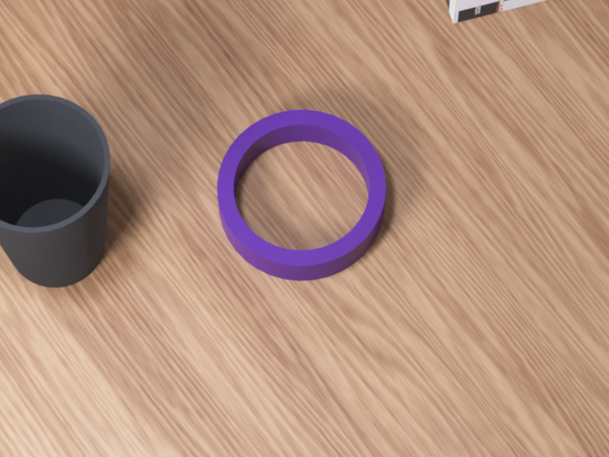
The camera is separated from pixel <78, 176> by 1.41m.
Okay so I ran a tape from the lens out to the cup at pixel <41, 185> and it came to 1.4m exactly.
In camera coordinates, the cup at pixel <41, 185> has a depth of 1.4m.
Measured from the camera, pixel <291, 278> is 1.4m away.
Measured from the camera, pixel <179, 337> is 1.39m away.
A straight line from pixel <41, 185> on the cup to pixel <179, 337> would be 0.11m long.
